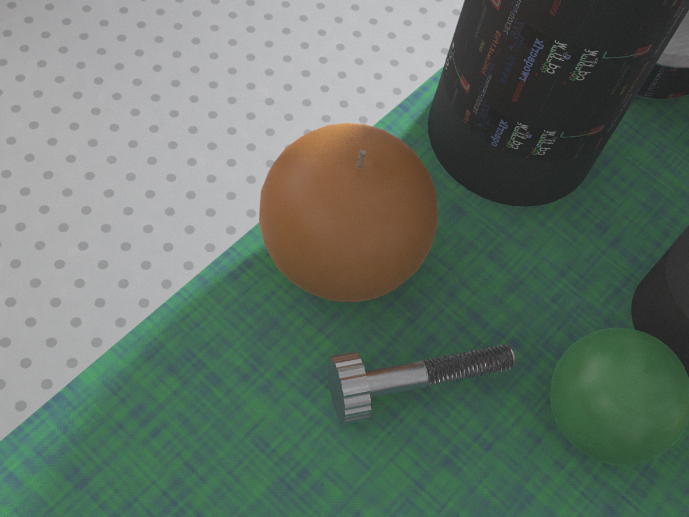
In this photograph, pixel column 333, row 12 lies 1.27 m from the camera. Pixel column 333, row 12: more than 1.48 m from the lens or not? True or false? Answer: False.
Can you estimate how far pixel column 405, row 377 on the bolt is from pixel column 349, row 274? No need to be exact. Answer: 0.04 m.
